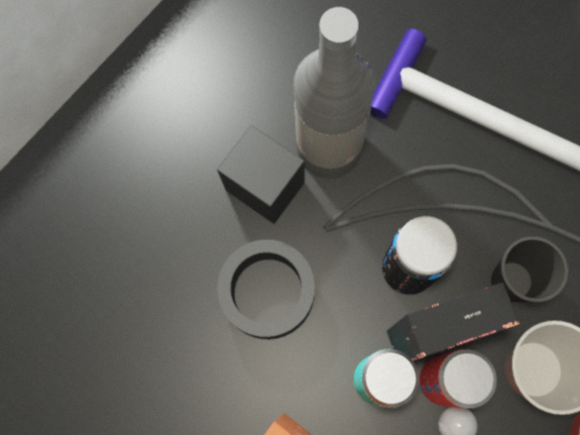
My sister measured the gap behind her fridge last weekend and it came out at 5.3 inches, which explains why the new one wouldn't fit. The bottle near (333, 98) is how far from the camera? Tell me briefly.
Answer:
Around 25.9 inches.
